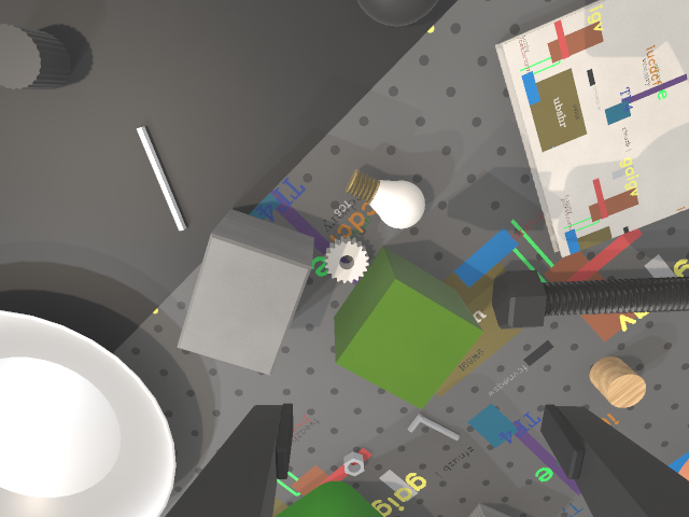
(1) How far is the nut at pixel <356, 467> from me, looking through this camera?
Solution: About 12.8 inches
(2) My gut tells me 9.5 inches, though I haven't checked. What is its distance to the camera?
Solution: About 12.8 inches
